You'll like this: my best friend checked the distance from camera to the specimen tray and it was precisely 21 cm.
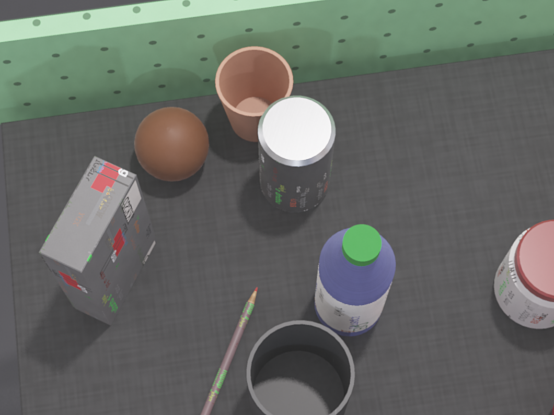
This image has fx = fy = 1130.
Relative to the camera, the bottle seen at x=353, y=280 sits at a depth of 89 cm.
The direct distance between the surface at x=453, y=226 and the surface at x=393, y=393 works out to 16.9 cm.
